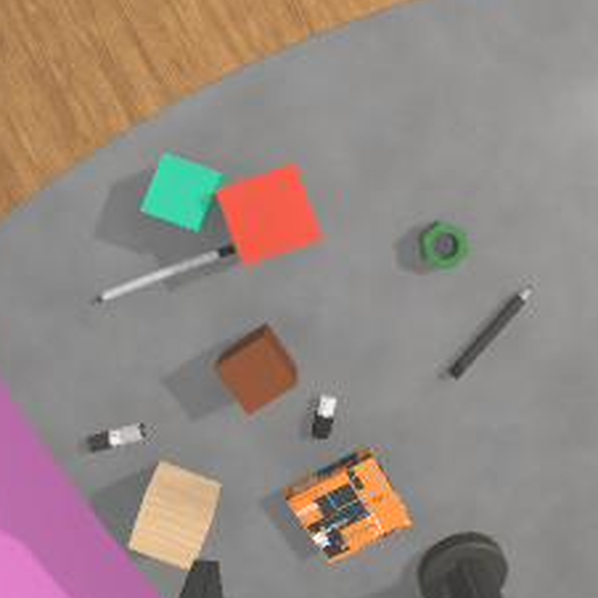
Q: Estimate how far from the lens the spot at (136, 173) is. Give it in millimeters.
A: 399 millimeters
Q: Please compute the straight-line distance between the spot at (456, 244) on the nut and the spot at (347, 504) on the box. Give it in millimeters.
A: 227 millimeters
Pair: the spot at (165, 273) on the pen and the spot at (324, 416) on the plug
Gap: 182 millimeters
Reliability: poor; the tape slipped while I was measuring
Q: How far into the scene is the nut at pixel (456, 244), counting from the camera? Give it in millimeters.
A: 401 millimeters
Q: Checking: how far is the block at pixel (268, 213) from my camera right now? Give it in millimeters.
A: 353 millimeters
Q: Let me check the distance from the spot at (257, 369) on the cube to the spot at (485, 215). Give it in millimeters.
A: 209 millimeters
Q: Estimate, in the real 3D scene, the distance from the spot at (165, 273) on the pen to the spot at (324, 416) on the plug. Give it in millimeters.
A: 167 millimeters
